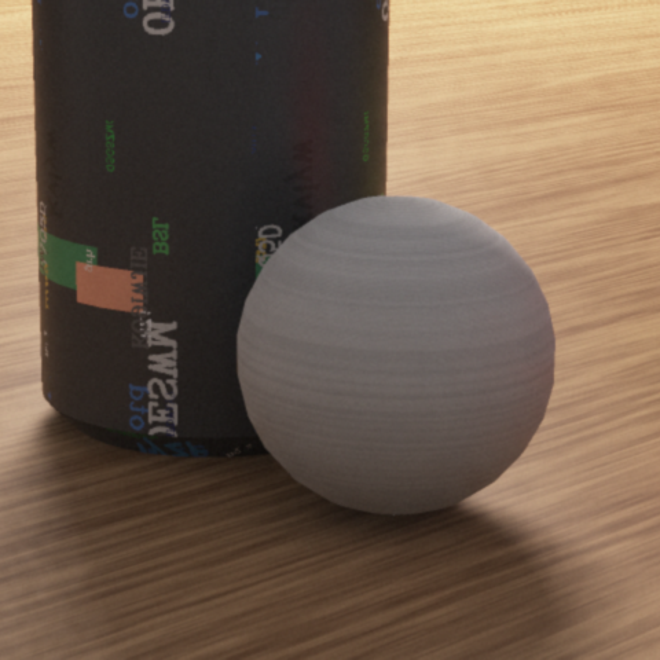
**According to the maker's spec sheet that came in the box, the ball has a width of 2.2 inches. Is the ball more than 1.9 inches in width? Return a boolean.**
True

